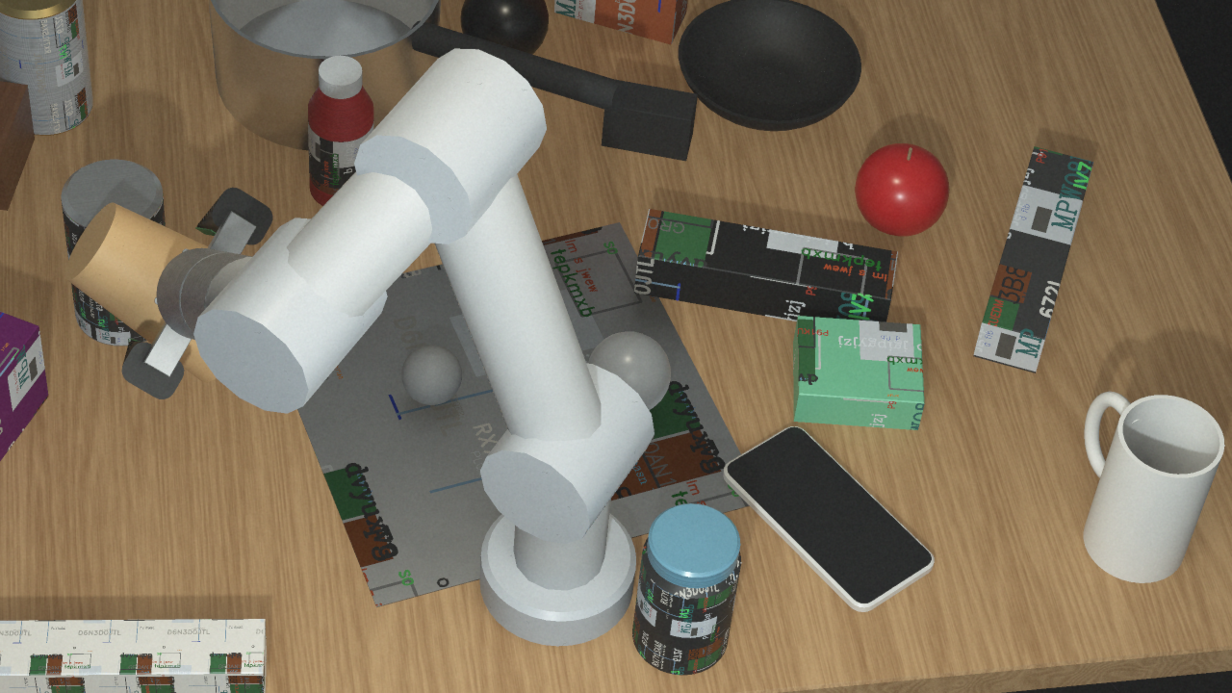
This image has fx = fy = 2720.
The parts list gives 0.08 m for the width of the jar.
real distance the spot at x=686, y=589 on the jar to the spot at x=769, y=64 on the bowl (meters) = 0.78
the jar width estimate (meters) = 0.08
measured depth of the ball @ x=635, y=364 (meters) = 2.44
